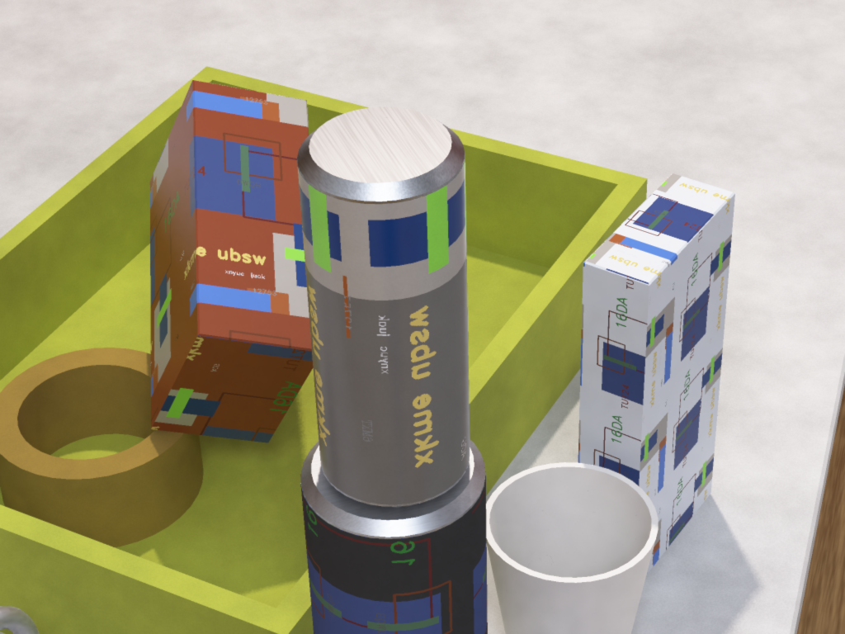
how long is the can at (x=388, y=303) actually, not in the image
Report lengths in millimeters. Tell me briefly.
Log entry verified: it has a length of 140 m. About 138 mm, going by the photo. Is 140 m a typo?
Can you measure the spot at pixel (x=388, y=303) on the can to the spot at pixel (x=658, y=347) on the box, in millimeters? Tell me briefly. About 292 mm apart.
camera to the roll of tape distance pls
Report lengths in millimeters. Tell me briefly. 981 mm.
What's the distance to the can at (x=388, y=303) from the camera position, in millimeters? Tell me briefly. 628 mm, roughly.
